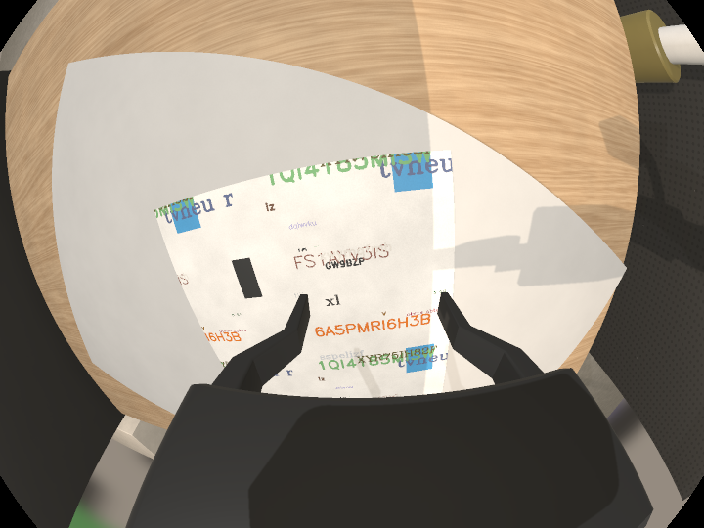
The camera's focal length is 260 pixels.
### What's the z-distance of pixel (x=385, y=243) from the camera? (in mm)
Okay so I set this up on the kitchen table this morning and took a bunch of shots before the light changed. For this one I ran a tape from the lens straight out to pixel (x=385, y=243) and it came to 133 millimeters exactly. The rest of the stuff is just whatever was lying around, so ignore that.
It's 133 millimeters away.

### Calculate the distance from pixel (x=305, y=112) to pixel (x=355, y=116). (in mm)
It comes to 24 millimeters.

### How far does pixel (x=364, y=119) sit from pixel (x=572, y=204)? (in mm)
143 millimeters

